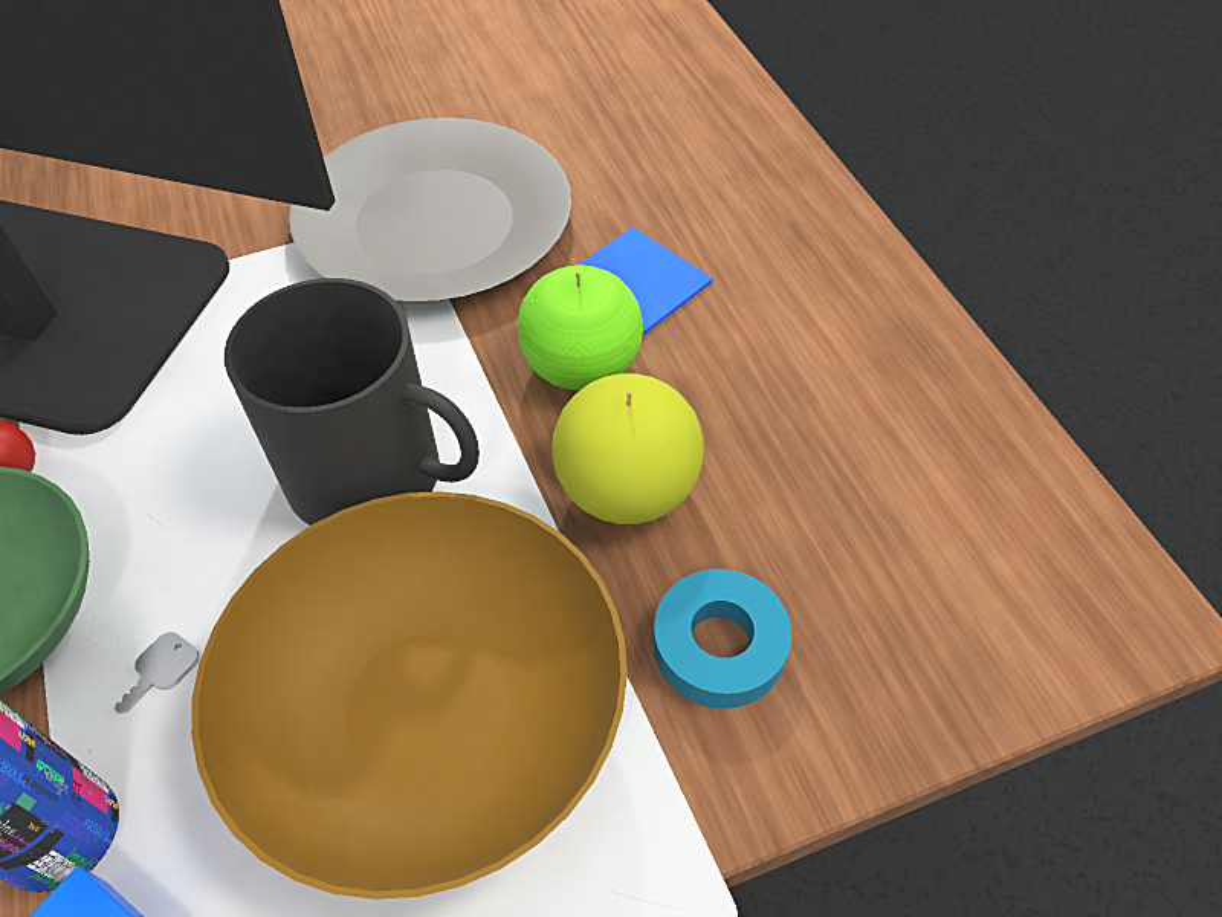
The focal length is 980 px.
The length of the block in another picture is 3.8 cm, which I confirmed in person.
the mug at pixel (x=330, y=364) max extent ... 12.2 cm
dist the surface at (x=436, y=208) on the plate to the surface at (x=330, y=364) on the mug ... 19.7 cm
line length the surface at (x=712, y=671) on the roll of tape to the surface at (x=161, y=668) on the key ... 27.9 cm
